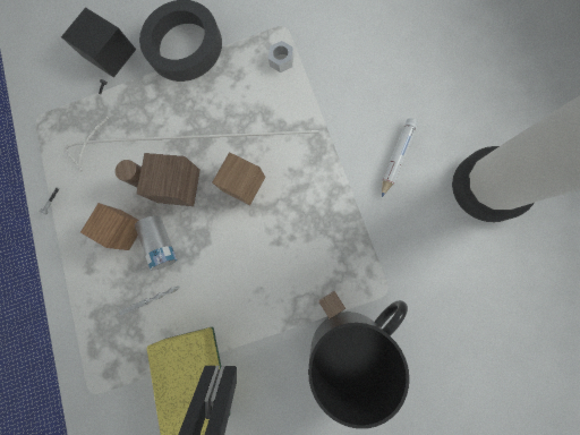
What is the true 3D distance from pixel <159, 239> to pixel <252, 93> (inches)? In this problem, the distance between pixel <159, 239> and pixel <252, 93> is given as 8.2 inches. 8.2 inches
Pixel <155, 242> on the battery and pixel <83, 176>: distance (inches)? approximately 5.8 inches
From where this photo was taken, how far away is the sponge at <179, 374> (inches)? approximately 12.5 inches
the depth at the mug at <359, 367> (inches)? approximately 13.1 inches
